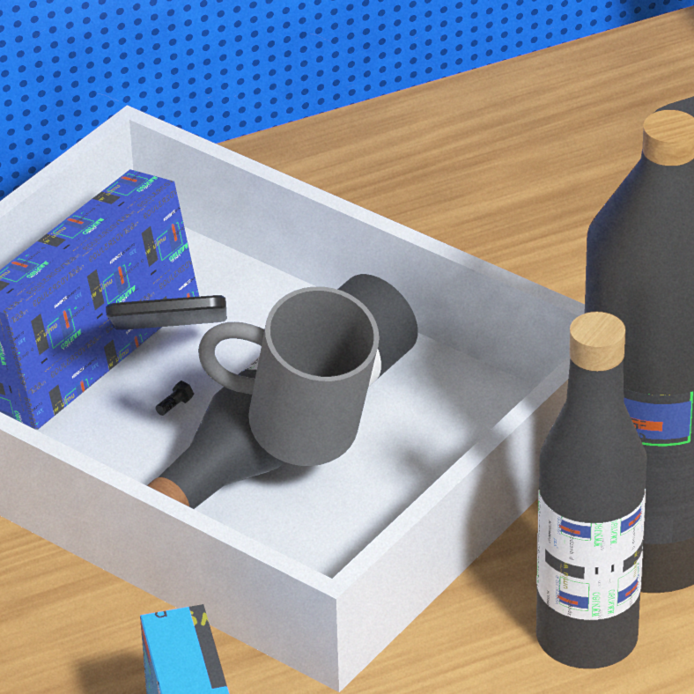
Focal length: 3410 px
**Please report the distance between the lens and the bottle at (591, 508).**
Around 6.2 ft.

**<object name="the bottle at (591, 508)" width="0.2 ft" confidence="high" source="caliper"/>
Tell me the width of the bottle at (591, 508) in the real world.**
0.2 ft.

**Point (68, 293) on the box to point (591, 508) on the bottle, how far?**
Around 1.4 ft.

